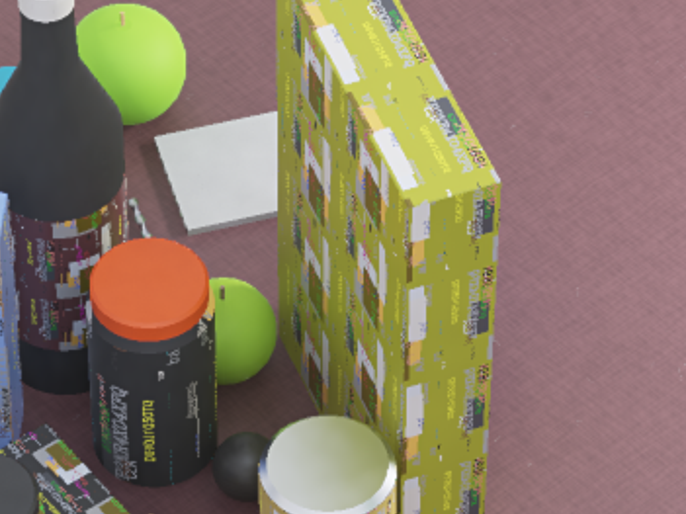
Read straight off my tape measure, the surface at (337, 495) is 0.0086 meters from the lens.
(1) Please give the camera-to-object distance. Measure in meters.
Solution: Roughly 2.4 meters. The 0.0086 meters figure must have the wrong number or unit.
